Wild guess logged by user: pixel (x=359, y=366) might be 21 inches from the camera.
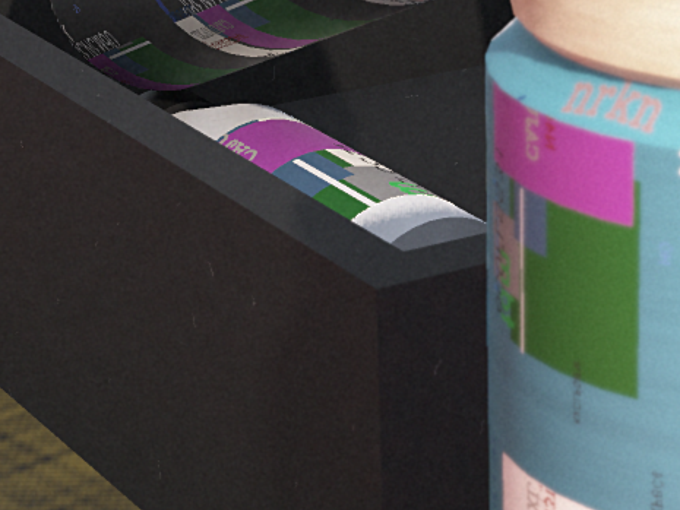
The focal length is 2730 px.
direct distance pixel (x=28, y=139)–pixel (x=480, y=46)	10 inches
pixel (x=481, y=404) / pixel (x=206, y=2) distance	6 inches
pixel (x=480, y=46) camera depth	30 inches
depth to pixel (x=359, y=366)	17 inches
